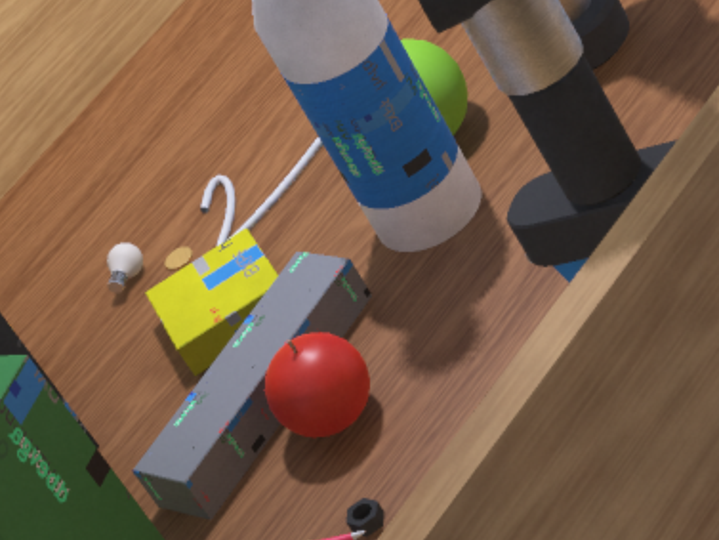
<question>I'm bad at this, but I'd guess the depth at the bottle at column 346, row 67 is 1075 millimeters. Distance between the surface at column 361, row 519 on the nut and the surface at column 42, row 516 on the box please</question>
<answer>I get 183 millimeters.</answer>
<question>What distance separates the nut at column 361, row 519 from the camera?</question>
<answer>Estimated at 1395 millimeters.</answer>
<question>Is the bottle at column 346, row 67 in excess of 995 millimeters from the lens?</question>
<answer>Yes.</answer>
